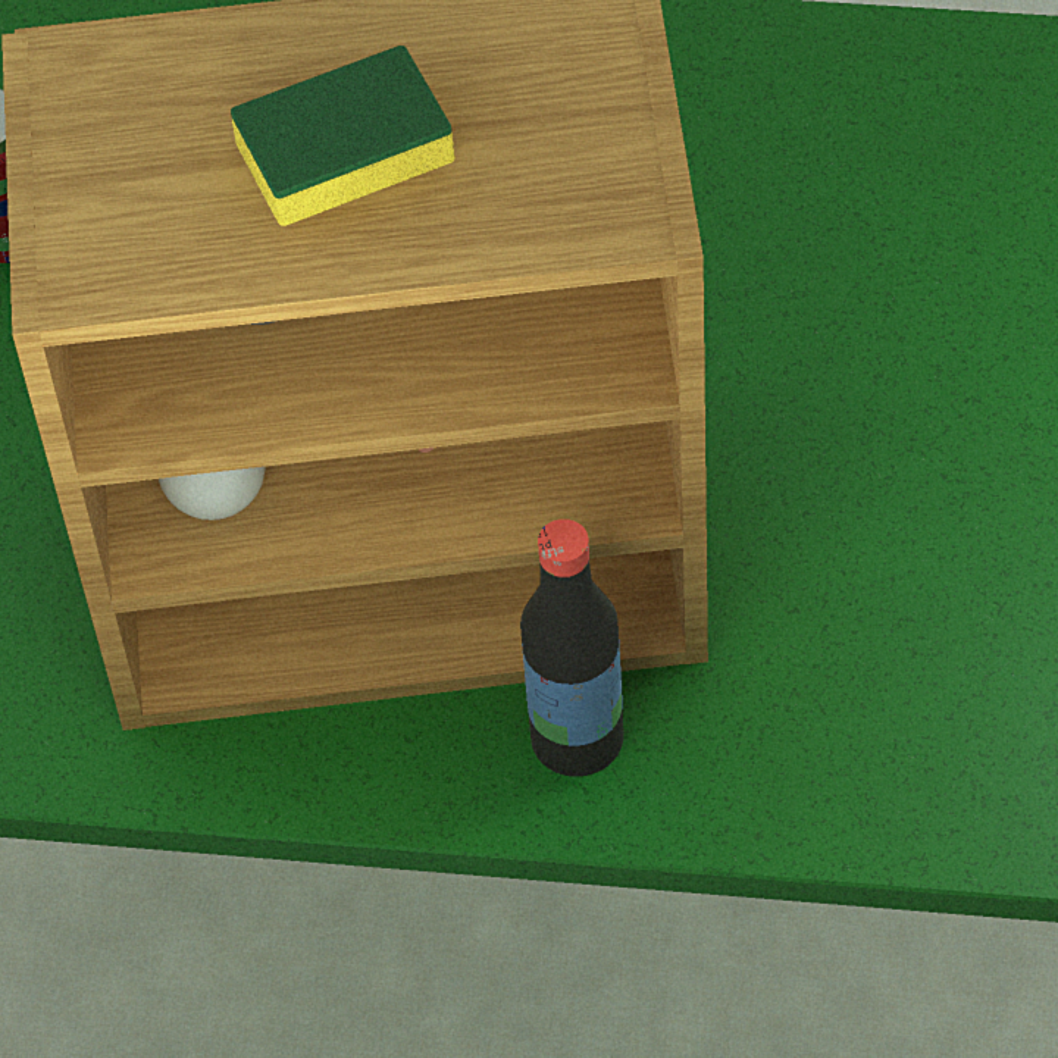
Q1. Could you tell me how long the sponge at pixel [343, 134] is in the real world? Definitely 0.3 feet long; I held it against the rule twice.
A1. 0.3 feet end to end.

